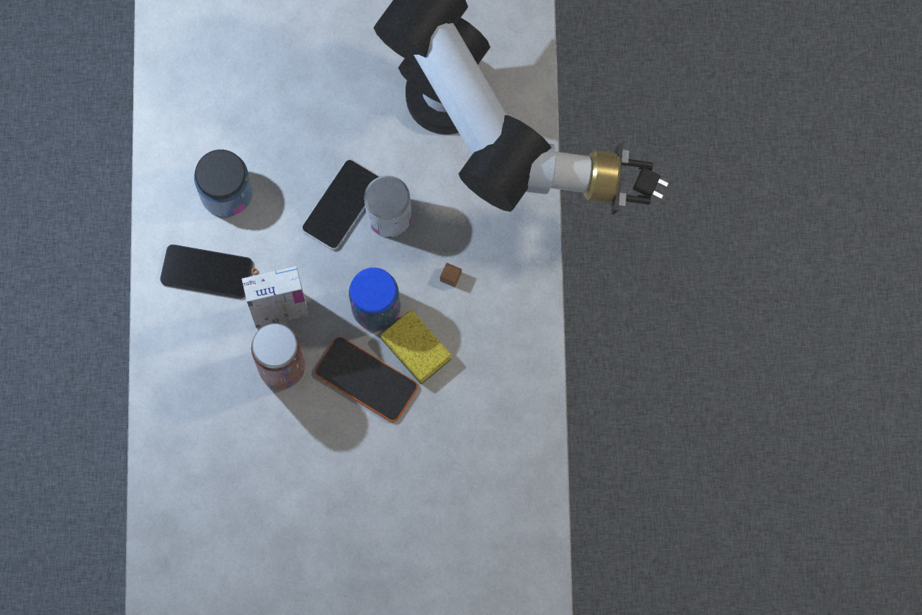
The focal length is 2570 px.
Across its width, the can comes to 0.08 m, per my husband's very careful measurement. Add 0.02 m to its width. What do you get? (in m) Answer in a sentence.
That comes to 0.1 m.
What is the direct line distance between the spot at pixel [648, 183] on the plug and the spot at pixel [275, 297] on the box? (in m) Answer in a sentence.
The distance from the spot at pixel [648, 183] on the plug to the spot at pixel [275, 297] on the box is 0.68 m.
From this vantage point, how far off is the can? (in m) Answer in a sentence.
The distance between the lens and the can is 4.61 m.
